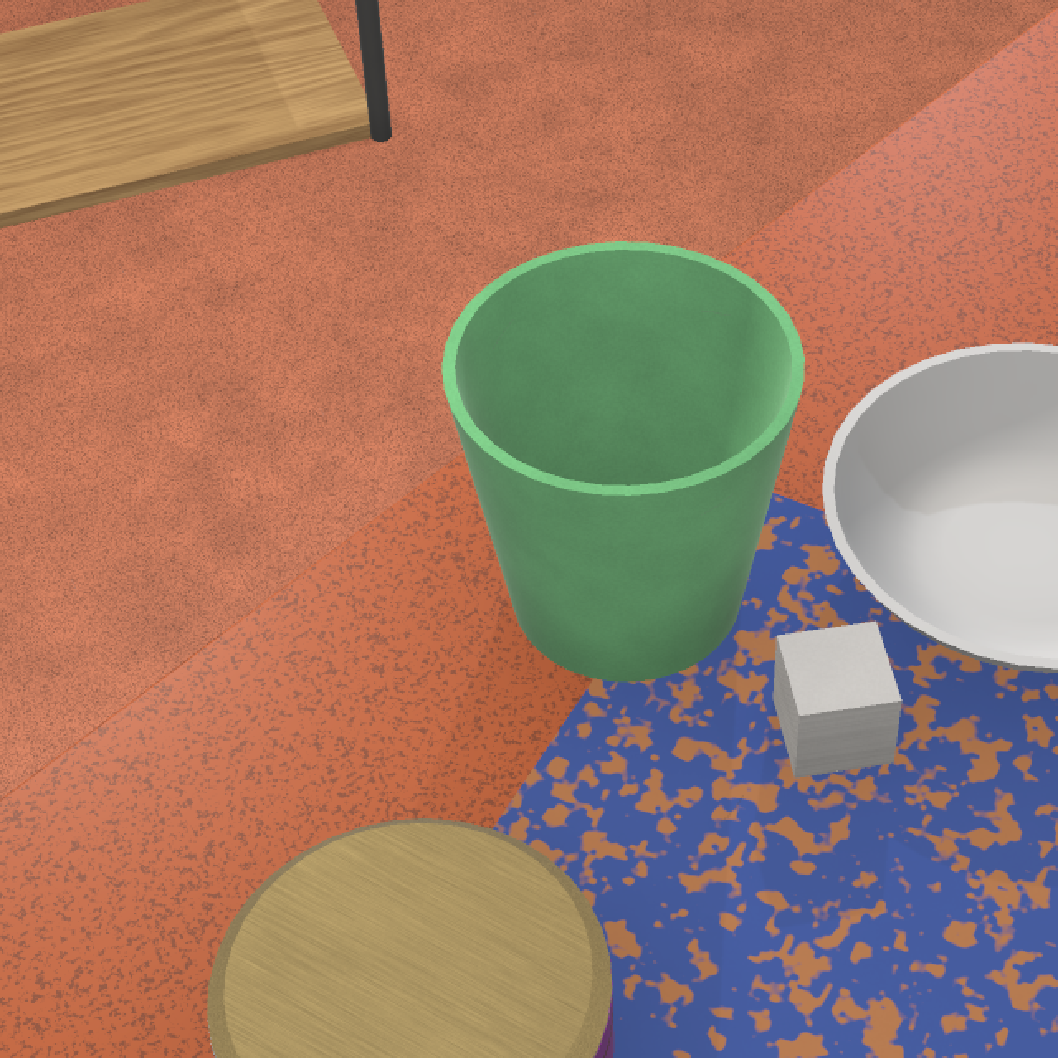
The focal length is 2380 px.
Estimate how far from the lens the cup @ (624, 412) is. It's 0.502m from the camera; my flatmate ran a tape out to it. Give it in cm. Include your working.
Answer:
Distance from the camera = 50.2 cm (your figure)
No estimate is needed, so the answer is 50.2 cm.
